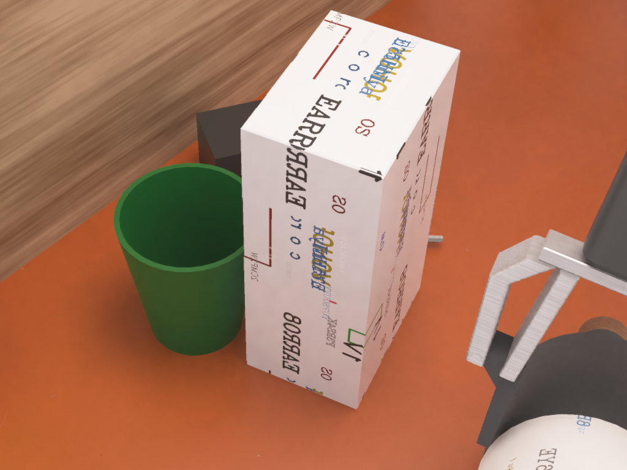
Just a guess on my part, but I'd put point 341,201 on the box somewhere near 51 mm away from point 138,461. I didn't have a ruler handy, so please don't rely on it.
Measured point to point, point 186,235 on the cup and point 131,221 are 46 mm apart.
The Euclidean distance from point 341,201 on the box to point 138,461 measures 193 mm.
